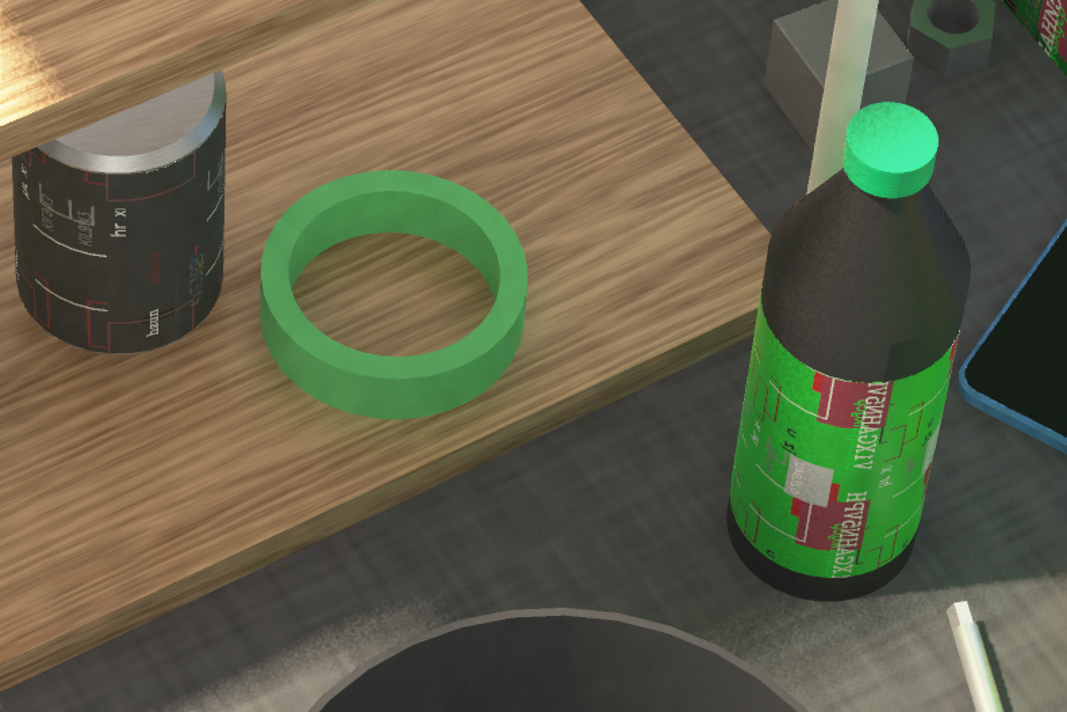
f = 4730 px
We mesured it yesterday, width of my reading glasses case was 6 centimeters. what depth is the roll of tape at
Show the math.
Real span: about 9.4 cm
Edge pixels: (261, 295), (525, 295)
Span in the image = 525 - 261 = 264 px
Distance from the camera = focal length * real span / span in the image = 4730 * 9.4 / 264 = 168.4 cm
